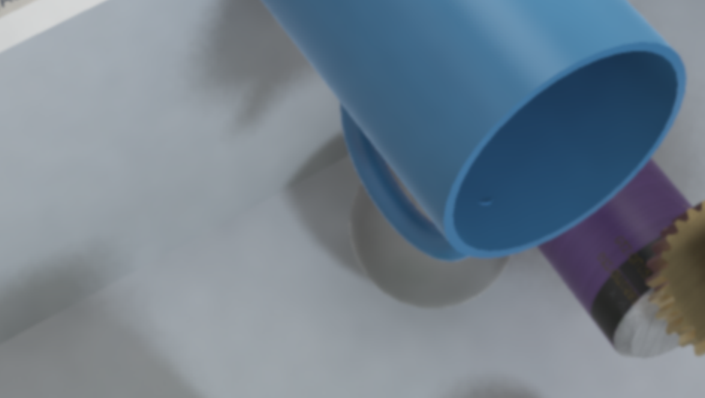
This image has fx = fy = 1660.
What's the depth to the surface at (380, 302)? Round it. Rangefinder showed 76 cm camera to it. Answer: 76 cm.
